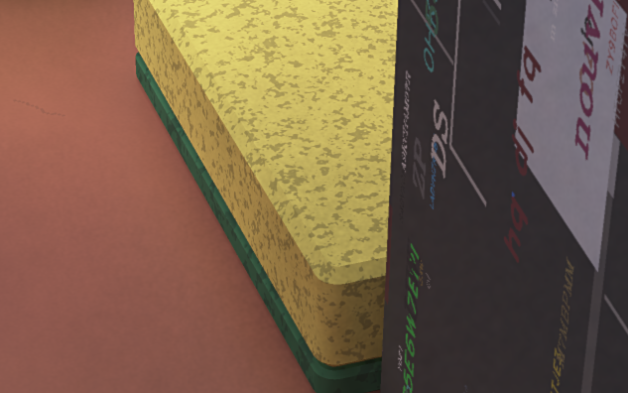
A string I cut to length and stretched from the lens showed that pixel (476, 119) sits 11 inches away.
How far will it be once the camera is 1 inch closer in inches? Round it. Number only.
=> 10
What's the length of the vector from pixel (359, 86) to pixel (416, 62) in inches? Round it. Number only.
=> 3
